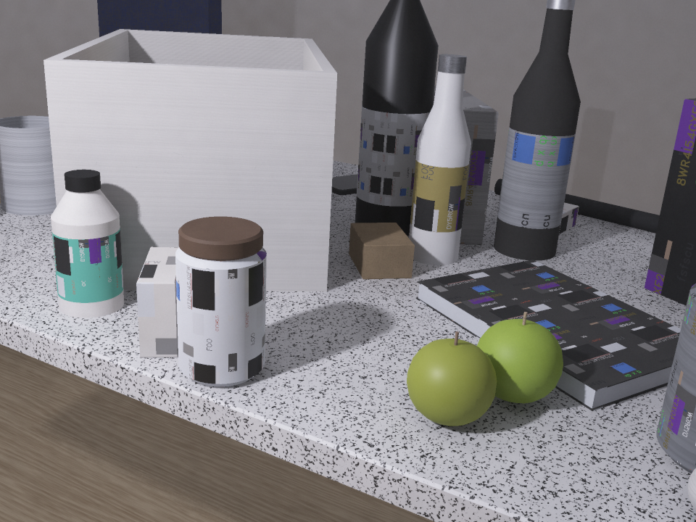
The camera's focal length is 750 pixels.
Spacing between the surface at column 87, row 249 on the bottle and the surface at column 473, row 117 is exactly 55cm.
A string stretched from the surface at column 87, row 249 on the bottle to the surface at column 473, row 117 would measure 55cm.
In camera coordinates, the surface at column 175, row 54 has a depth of 121.5cm.
